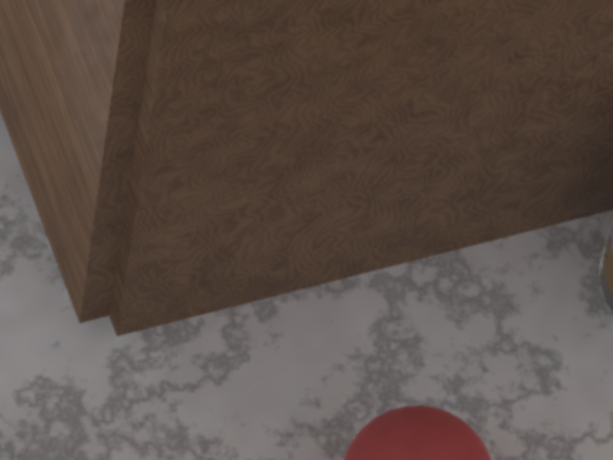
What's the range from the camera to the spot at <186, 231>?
2.21 metres.
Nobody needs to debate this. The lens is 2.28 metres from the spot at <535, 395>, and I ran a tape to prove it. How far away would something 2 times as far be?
4.56 metres.
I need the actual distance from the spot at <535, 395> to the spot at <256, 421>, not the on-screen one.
0.13 metres.
